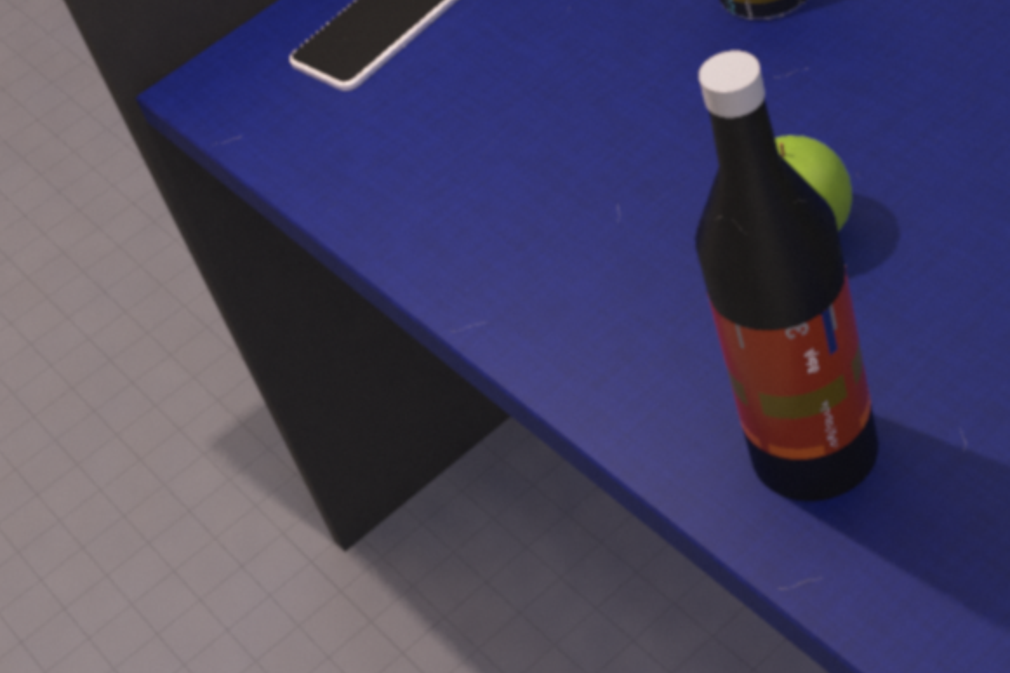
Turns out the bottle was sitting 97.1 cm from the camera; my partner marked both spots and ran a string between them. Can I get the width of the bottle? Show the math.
Depth ≈ 97.1 cm (given)
Endpoints: (708, 293), (843, 259)
Apparent span = √((843 - 708)² + (293 - 259)²) = 139 px
Focal length ≈ 1970 px
Physical span = depth × apparent span / focal length = 97.1 × 139 / 1970 = 6.9 cm
